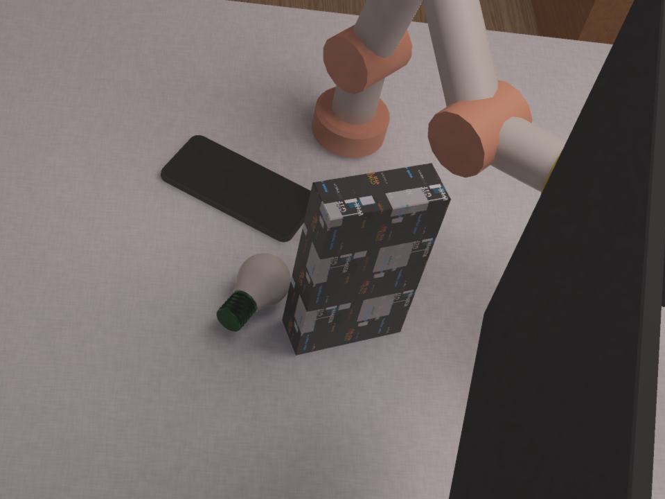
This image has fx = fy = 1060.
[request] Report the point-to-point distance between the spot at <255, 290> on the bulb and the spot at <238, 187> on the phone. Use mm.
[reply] 146
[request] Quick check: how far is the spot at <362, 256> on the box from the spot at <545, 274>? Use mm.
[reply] 250
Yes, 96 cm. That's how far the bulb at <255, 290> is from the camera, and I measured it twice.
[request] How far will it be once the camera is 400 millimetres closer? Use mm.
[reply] 560
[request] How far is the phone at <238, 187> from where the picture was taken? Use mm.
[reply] 1075
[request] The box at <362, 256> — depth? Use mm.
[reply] 877
